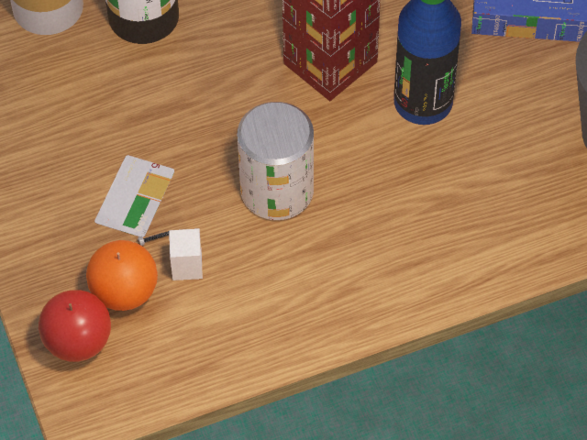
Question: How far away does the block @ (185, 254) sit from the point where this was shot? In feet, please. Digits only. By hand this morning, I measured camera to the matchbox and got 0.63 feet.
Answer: 6.2

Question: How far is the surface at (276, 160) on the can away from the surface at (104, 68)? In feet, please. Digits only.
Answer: 0.9

